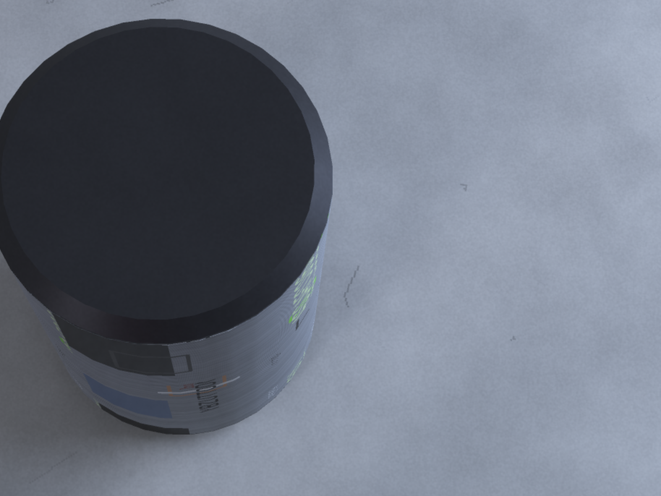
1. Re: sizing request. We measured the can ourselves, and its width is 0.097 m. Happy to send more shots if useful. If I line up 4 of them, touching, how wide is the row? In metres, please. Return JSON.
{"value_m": 0.388}
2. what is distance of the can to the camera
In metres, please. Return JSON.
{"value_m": 0.403}
